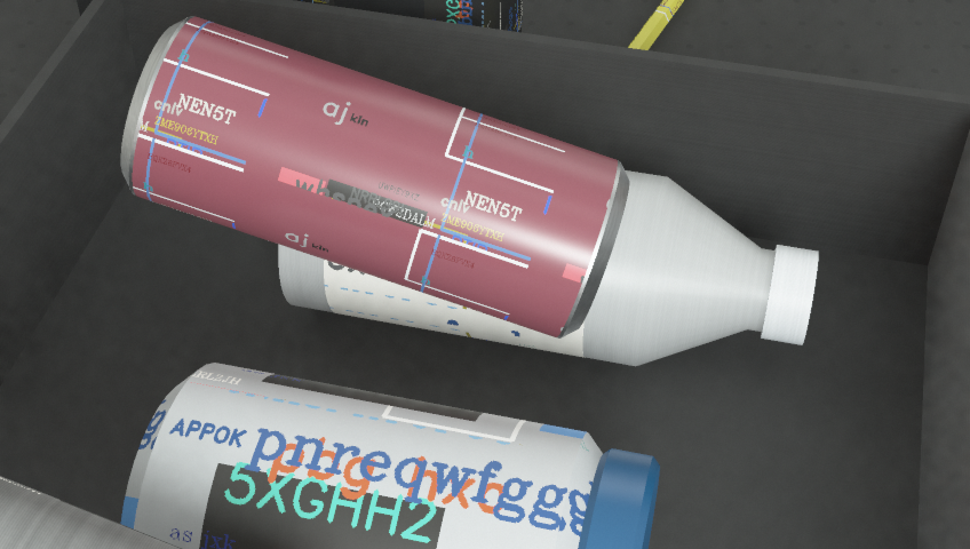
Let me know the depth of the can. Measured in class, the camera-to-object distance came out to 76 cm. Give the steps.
Depth = 76.0 cm (from the question)
Answer: 76.0 cm
